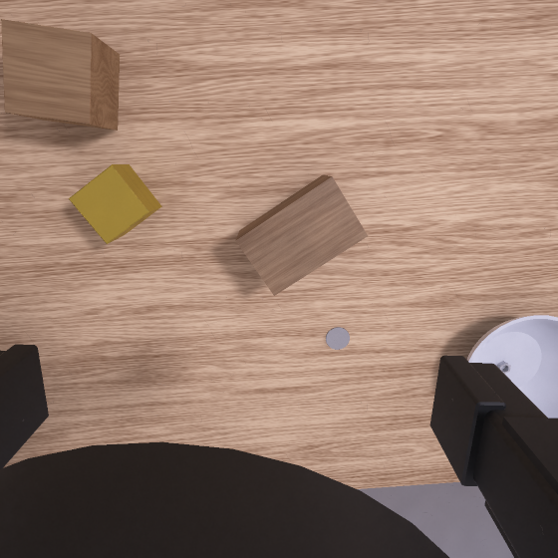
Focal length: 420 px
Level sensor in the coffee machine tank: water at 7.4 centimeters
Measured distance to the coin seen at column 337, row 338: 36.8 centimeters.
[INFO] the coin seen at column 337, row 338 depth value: 36.8 centimeters
